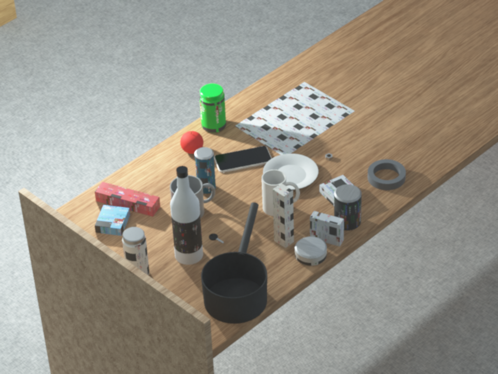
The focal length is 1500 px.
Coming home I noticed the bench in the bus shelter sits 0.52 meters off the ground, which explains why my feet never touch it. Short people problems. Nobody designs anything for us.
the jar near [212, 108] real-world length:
0.15 meters
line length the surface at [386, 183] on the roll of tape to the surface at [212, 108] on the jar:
0.56 meters
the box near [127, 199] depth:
4.17 meters
